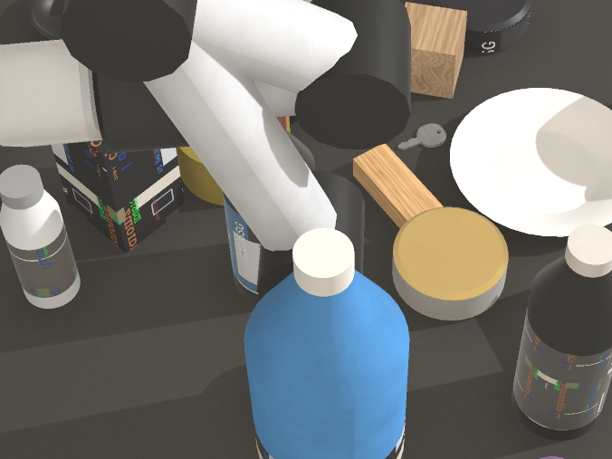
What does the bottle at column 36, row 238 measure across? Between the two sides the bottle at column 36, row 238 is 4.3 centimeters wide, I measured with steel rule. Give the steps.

Real size = 4.3 cm (as stated)
Answer: 4.3 cm
